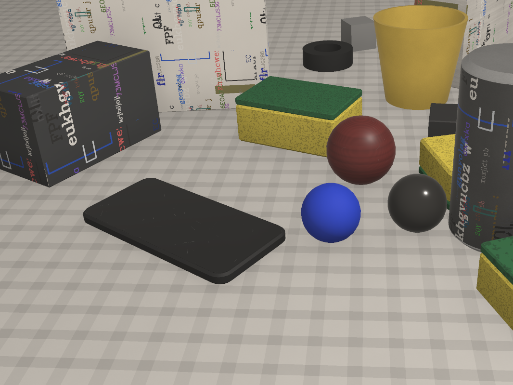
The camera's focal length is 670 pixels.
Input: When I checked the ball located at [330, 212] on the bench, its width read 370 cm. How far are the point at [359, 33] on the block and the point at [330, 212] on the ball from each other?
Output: about 42.9 cm
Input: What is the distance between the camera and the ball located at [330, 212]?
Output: about 42.9 cm
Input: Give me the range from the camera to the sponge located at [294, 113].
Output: about 55.9 cm
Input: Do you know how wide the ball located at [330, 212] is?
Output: 370 cm can't be right. It looks like about 3.8 cm.
